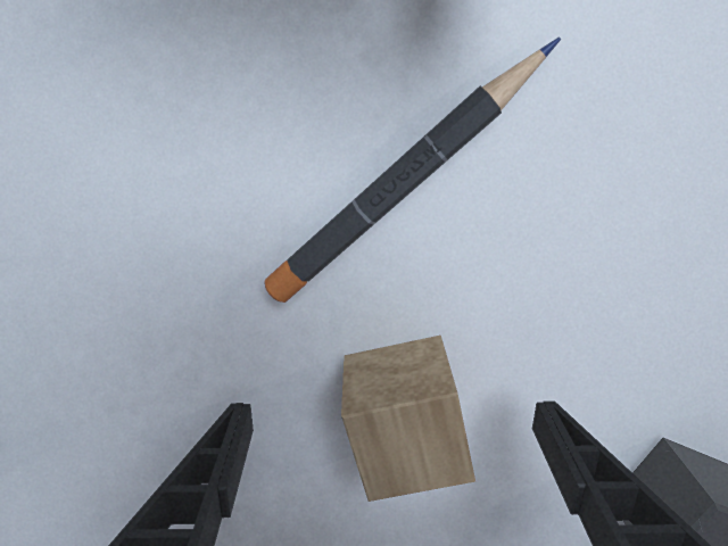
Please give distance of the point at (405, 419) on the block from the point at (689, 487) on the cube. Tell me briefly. Roughly 10 cm.
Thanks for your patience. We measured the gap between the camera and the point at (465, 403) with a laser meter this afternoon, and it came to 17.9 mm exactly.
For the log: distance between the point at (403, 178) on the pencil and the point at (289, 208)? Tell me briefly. Close to 3.5 cm.
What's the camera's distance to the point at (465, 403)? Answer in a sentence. It looks closer to 17.9 cm, so I'd double-check that 17.9 mm.
